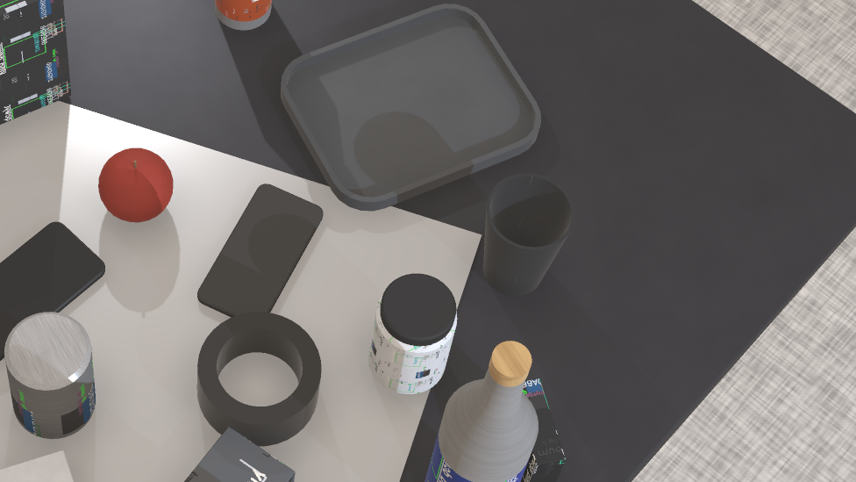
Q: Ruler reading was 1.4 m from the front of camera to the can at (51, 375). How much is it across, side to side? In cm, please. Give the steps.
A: Depth ≈ 140.0 cm, as given
Edges: (8, 382), (92, 368)
Size in the image = √((92 − 8)² + (382 − 368)²) = 85 px
Focal length ≈ 1960 px
Physical size = depth × size in the image ÷ focal length = 140.0 × 85 ÷ 1960 = 6.1 cm
